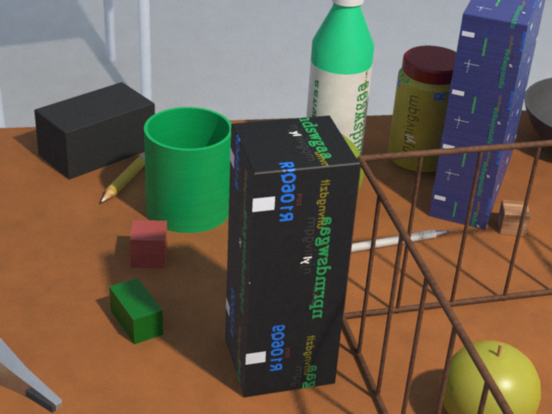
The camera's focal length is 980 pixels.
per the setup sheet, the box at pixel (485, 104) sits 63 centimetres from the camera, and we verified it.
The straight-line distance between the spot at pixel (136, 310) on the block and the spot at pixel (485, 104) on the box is 26 centimetres.
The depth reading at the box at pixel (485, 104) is 63 centimetres.
